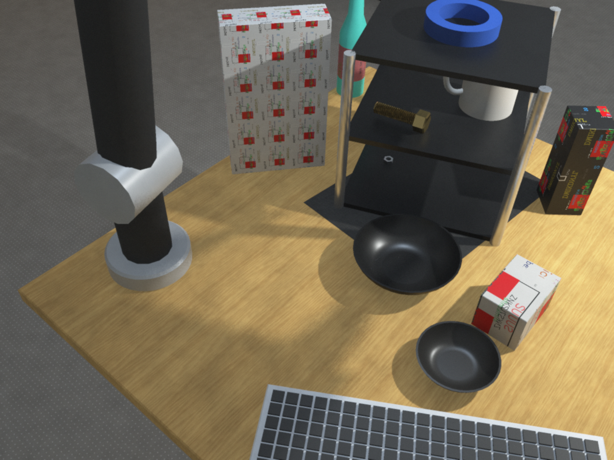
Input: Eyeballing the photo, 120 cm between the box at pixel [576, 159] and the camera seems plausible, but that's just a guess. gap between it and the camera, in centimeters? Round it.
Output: I'd estimate 101 cm.
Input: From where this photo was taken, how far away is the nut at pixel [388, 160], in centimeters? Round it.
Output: It's about 117 cm away.
